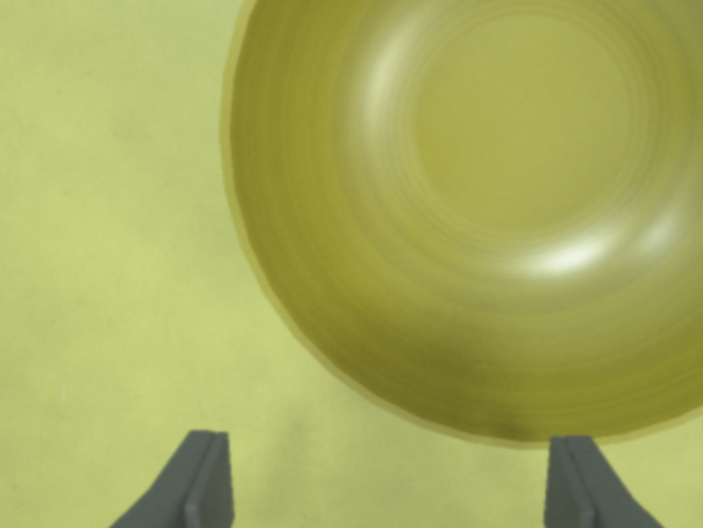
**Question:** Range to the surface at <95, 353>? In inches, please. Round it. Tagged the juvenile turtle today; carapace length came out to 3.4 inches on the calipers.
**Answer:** 11 inches

